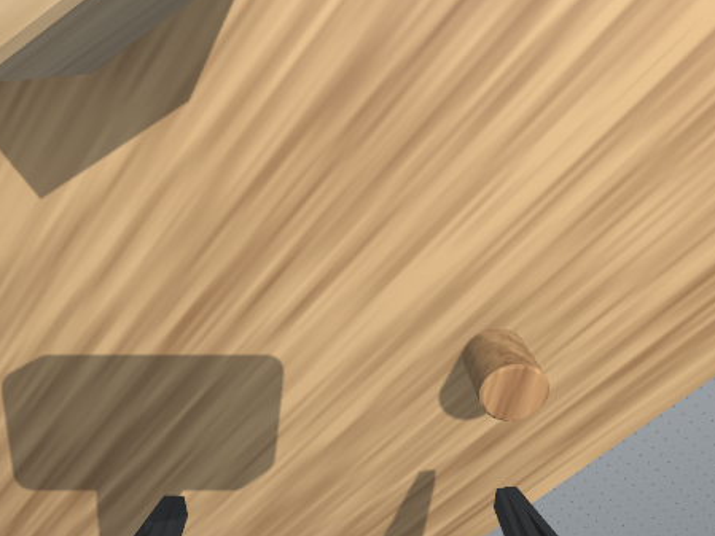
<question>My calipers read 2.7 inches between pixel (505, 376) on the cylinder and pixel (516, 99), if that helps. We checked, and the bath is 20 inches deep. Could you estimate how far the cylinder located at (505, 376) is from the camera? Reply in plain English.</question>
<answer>That's 5.3 inches.</answer>
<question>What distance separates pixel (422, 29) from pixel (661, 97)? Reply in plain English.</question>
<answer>I get 2.4 inches.</answer>
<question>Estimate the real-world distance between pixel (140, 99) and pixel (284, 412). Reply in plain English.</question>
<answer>3.9 inches</answer>
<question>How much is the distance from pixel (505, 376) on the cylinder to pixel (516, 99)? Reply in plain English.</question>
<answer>It comes to 2.7 inches.</answer>
